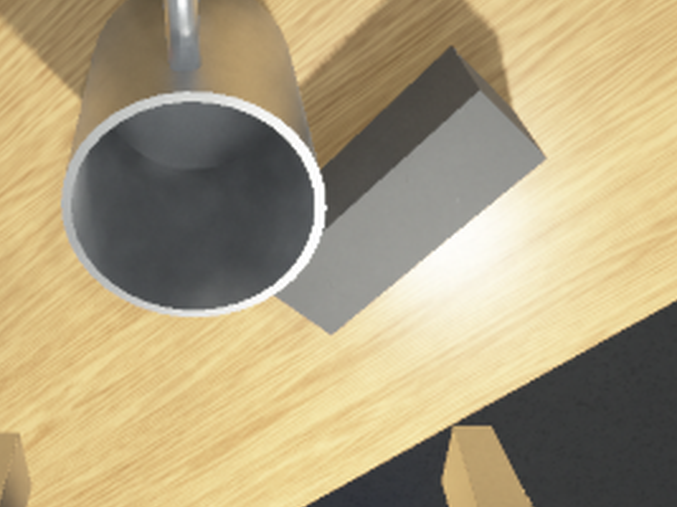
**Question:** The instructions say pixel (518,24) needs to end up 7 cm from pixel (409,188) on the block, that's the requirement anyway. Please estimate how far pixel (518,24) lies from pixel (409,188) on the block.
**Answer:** ~8.2 cm.

